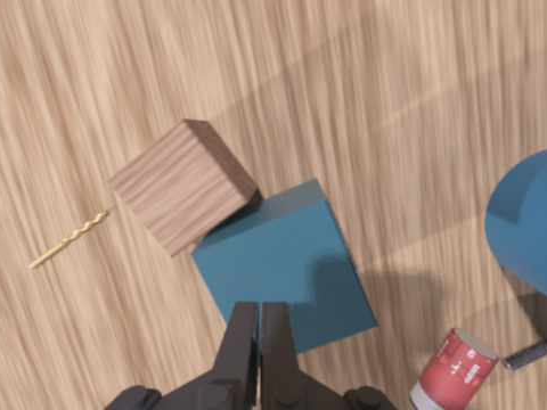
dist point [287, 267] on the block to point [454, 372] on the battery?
approximately 4.8 in

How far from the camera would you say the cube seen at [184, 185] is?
approximately 5.8 in

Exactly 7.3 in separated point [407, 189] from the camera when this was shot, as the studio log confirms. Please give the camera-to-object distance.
7.3 in

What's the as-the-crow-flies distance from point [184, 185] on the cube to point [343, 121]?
approximately 3.5 in

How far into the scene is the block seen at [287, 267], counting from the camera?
approximately 5.4 in

